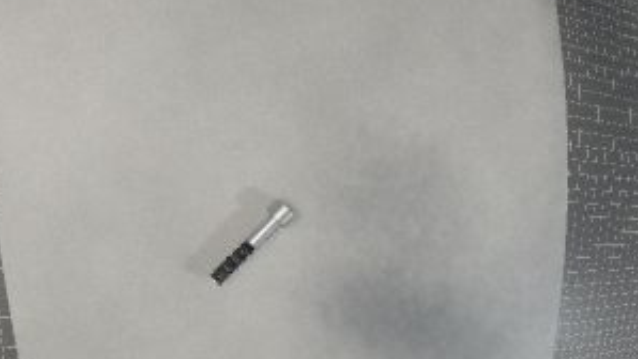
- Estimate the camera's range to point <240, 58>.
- 28.9 centimetres
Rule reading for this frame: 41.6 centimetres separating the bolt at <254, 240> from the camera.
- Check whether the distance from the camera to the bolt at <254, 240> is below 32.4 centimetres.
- no
